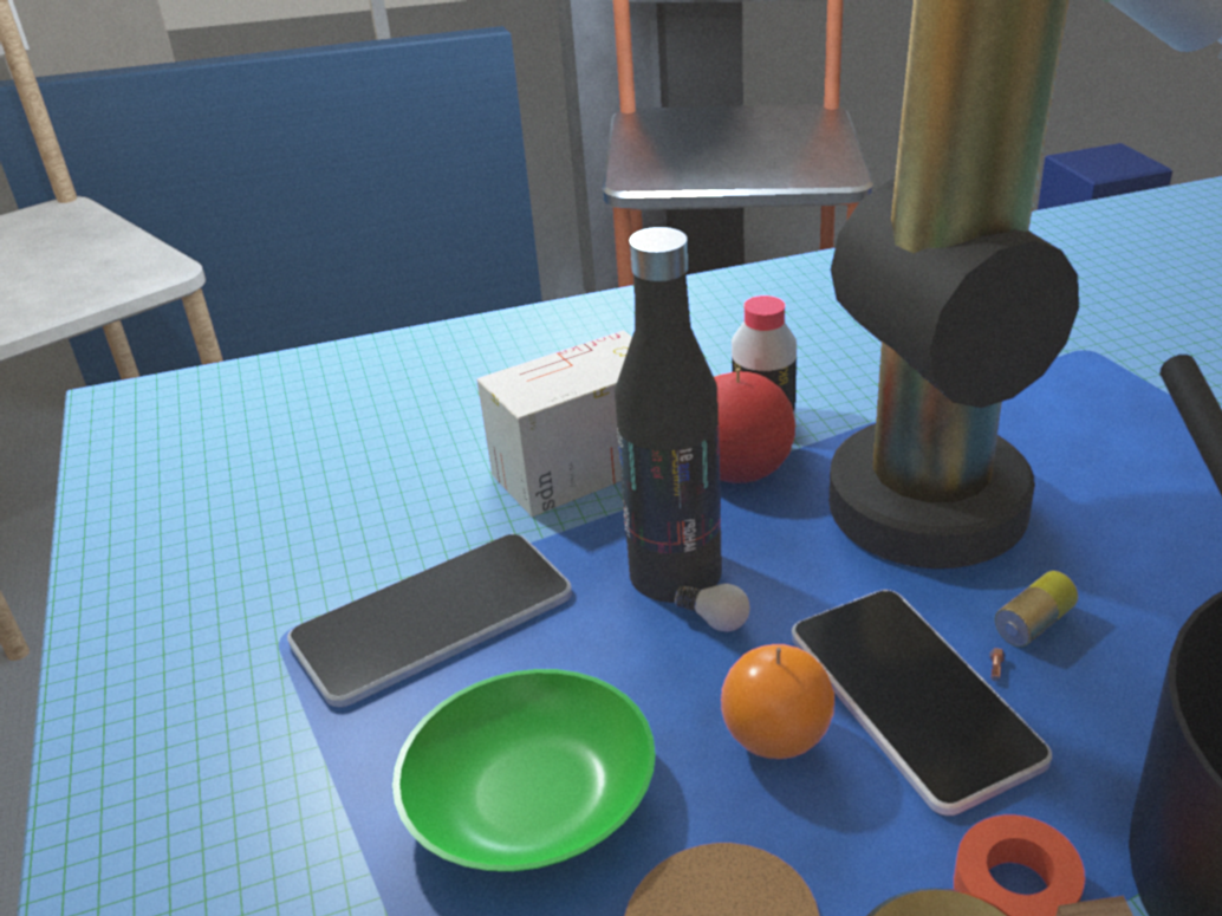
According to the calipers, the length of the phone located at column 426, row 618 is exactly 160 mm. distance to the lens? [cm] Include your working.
True size = 16.0 cm (your figure)
Endpoints: (307, 672), (549, 562)
Apparent size = √((549 - 307)² + (672 - 562)²) = 266 px
Focal length ≈ 1190 px
Distance from the camera = focal length · true size / apparent size = 1190 · 16.0 / 266 = 71.6 cm
